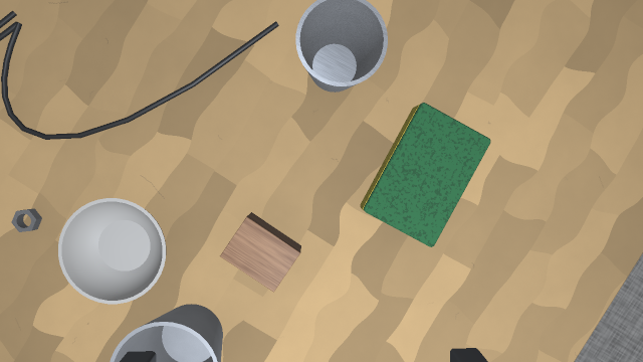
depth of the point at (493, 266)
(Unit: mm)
453 millimetres.
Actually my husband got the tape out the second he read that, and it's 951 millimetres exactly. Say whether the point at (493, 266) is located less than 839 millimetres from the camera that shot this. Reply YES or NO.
NO.
